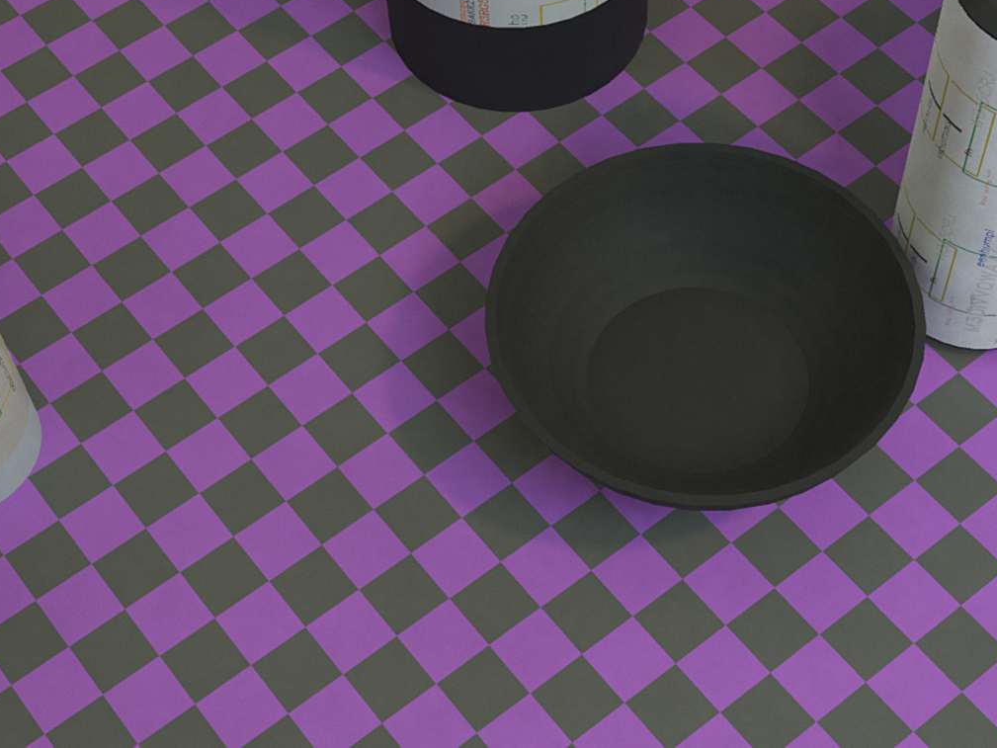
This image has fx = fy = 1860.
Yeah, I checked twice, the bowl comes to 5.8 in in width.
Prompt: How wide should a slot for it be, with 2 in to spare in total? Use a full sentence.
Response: Going by the figure you gave, it's 7.8 in.

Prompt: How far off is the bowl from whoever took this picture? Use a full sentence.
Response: The depth of the bowl is 26.4 in.

